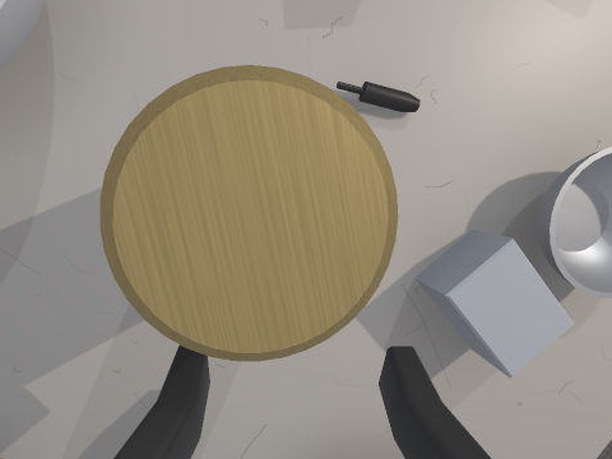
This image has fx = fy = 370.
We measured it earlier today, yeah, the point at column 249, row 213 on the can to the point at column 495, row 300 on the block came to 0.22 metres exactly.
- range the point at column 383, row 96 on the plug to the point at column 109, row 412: 0.31 metres.
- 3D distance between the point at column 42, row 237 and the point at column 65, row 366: 0.1 metres.
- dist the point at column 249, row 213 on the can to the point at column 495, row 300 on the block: 0.22 metres.
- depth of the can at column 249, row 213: 0.11 metres.
